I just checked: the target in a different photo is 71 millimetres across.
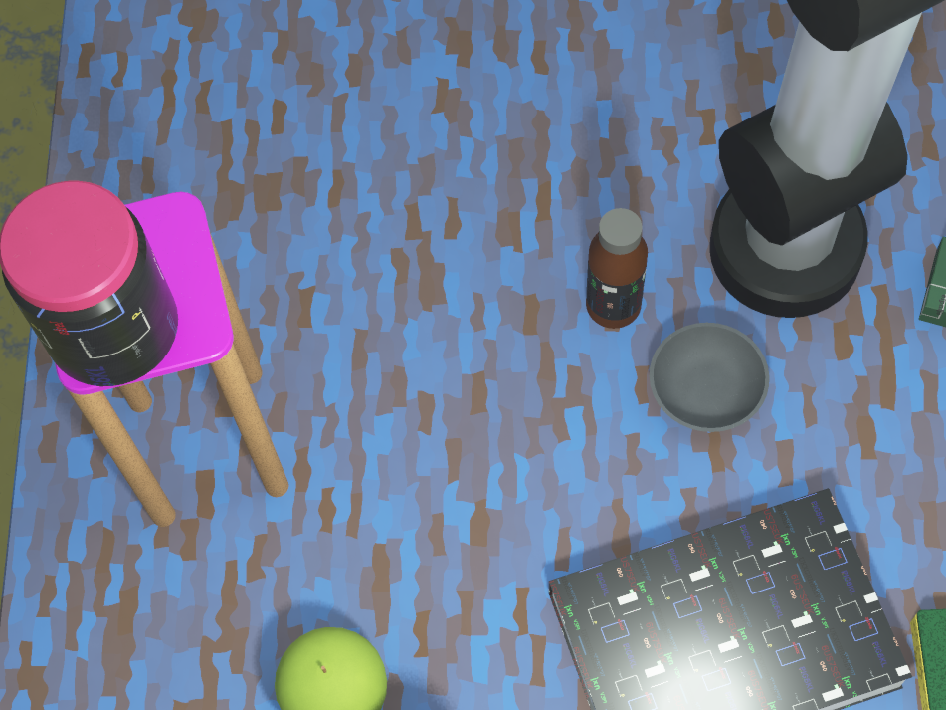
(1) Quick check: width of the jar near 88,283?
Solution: Roughly 78 millimetres
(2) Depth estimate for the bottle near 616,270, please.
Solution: Roughly 1227 millimetres
